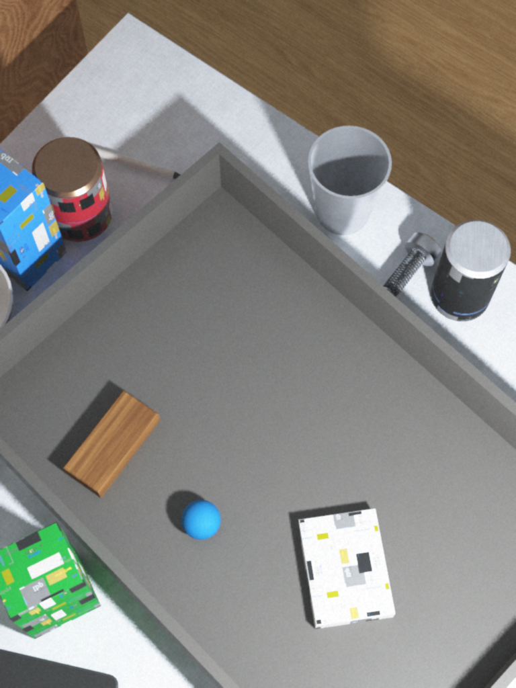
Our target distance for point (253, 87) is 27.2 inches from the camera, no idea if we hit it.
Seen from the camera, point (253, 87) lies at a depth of 84.8 inches.
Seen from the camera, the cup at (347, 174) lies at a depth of 52.7 inches.
